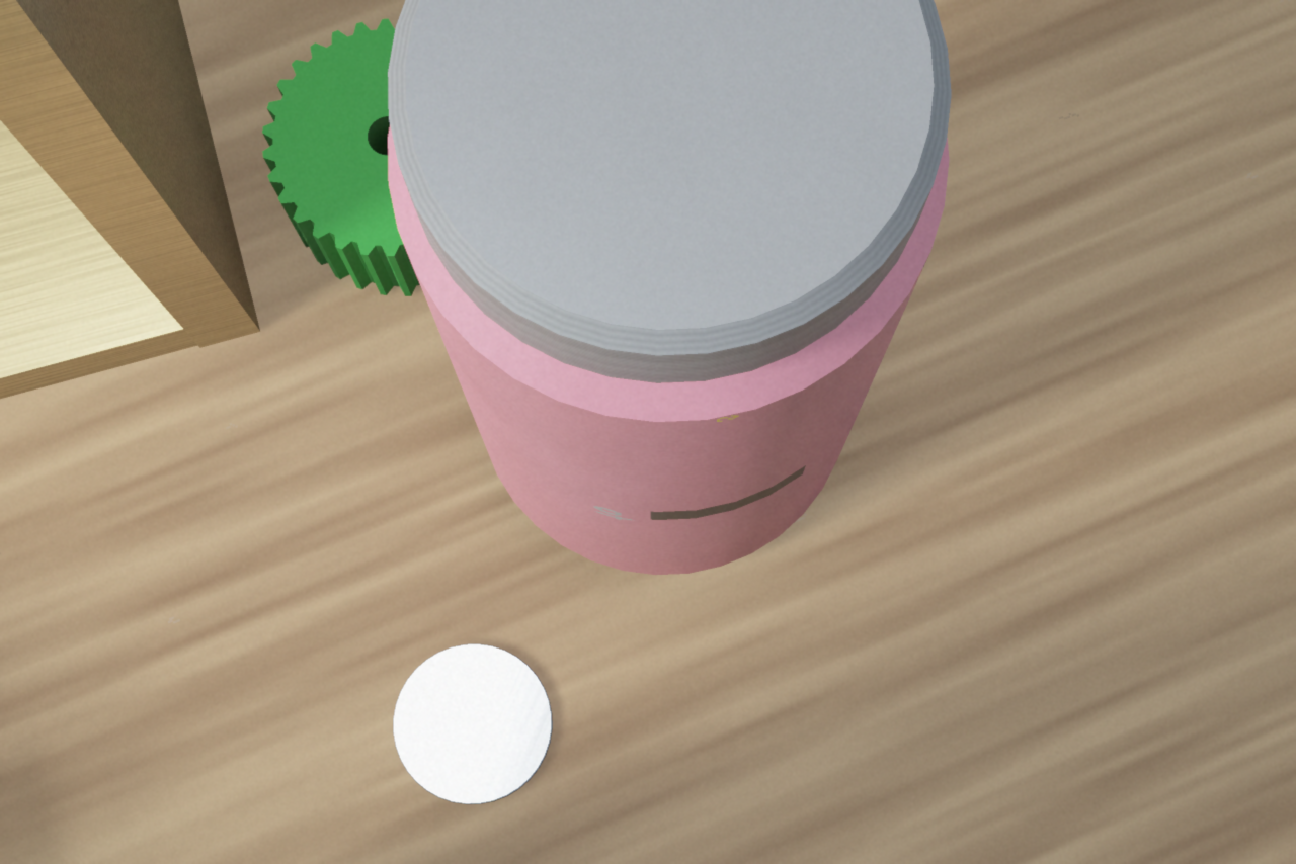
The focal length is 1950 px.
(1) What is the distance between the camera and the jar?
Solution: The camera is 18.7 cm from the jar.
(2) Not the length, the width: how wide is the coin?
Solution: Maybe 2.5 cm.
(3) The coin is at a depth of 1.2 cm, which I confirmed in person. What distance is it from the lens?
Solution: That 1.2 cm doesn't fit this picture. I'd estimate 31 cm.
